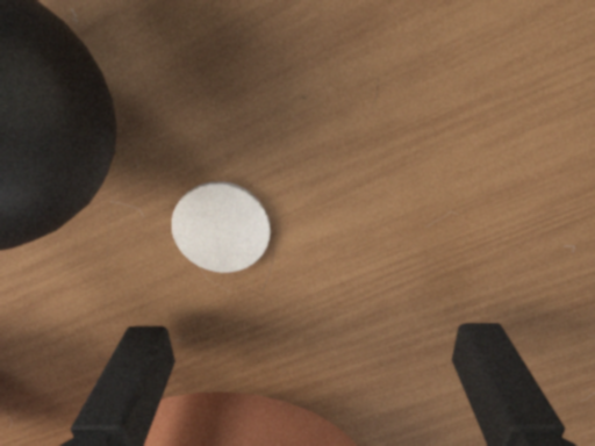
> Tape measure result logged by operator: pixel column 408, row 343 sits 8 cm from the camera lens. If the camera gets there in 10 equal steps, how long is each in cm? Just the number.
0.8
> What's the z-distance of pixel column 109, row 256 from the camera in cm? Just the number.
7.2
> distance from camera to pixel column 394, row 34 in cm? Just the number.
5.7
